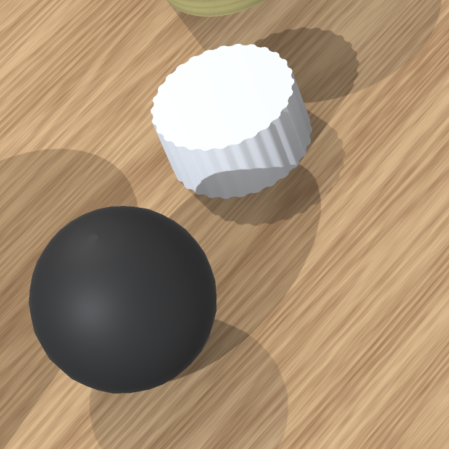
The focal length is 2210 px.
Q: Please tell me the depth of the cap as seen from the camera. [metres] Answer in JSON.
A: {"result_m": 0.721}
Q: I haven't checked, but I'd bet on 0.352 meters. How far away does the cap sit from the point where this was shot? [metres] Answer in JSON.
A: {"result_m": 0.721}
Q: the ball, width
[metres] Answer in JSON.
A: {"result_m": 0.056}
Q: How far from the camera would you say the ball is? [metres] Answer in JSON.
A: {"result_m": 0.643}
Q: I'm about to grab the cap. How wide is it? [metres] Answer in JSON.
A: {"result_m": 0.048}
